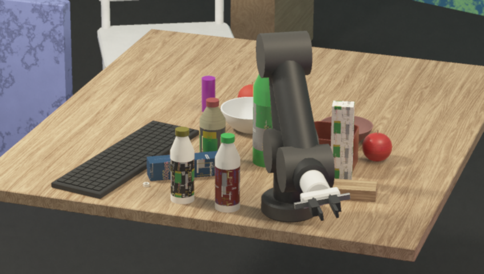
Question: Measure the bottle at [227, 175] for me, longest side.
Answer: 0.17 m

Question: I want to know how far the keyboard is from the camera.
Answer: 4 m

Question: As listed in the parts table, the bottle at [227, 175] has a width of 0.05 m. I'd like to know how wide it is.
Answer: 0.05 m

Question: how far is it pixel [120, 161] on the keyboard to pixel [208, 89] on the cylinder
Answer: 0.38 m

